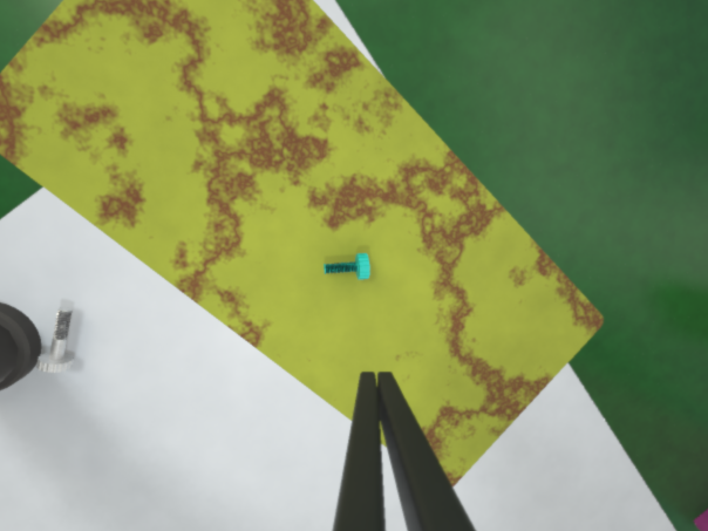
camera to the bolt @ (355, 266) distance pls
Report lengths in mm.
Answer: about 402 millimeters
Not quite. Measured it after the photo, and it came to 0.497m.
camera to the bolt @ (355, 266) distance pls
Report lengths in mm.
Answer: 497 millimeters
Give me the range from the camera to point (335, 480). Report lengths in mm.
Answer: about 571 millimeters
